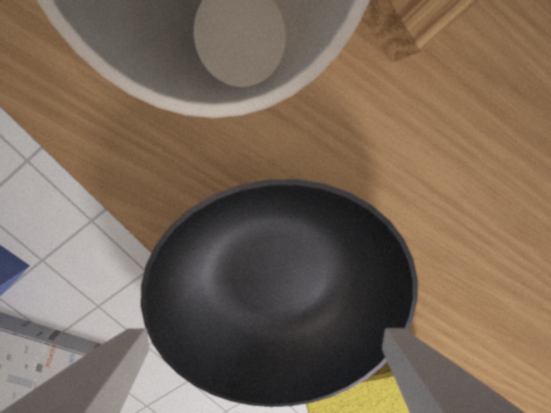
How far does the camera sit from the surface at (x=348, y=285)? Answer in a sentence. The surface at (x=348, y=285) has a depth from the camera of 19.1 centimeters.
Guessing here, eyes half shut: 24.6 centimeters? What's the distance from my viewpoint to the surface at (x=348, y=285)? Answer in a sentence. Measured from the camera, the surface at (x=348, y=285) is 19.1 centimeters away.
